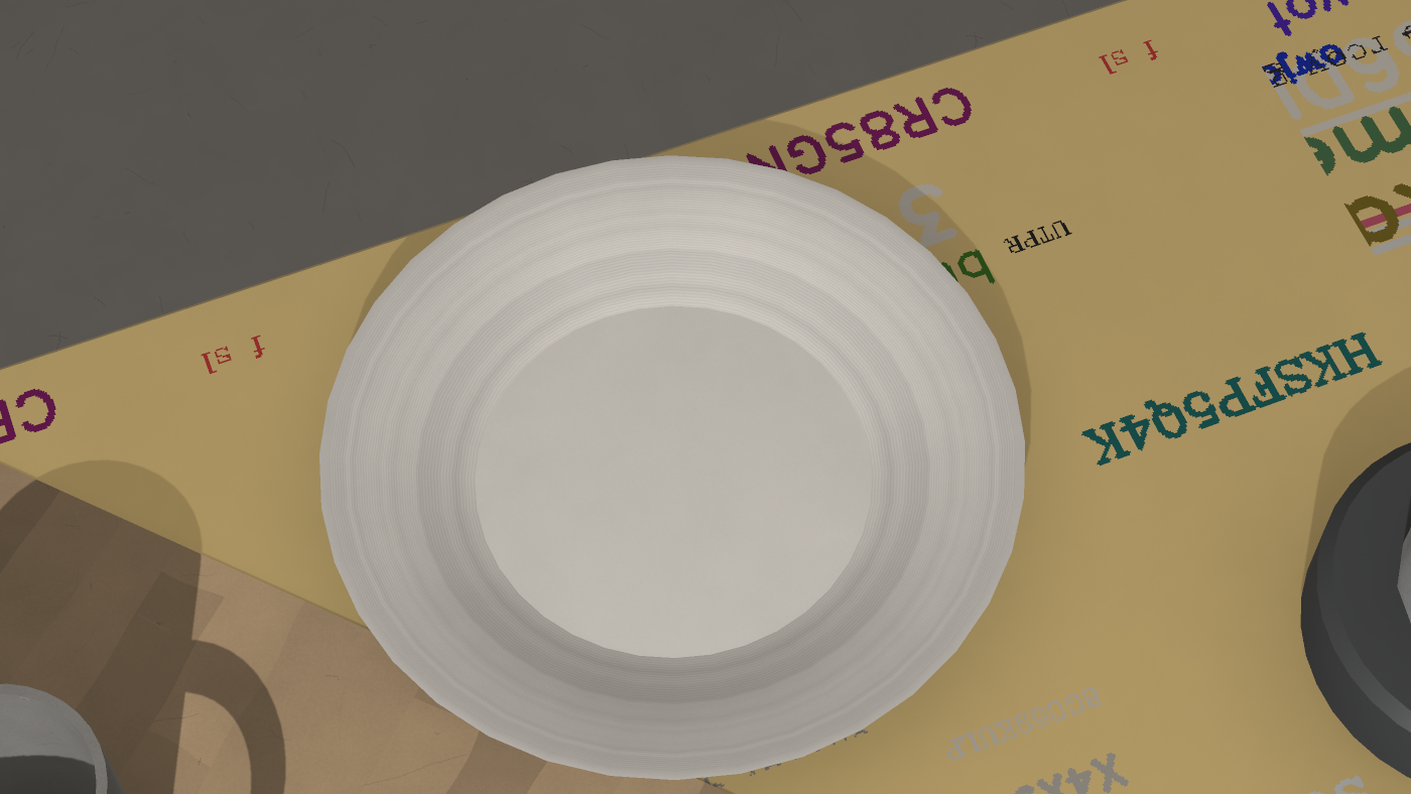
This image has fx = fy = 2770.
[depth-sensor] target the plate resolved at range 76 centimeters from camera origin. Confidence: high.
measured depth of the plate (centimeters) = 76
